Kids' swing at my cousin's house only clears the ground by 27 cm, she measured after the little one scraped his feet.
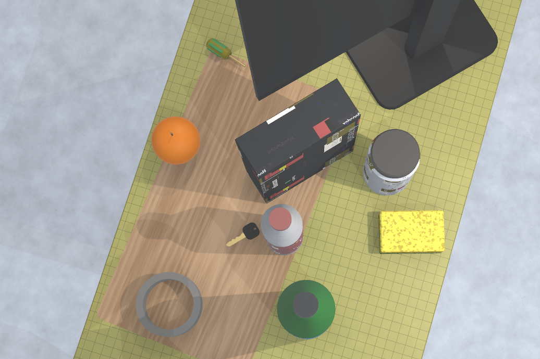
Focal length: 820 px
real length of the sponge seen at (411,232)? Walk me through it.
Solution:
Depth: about 123.7 cm
Opposite edges: (379, 232), (443, 231)
Span in the image = sqrt((443 - 379)^2 + (232 - 231)^2) = 64 px
Real span = depth * span in the image / focal length = 123.7 * 64 / 820 = 9.7 cm
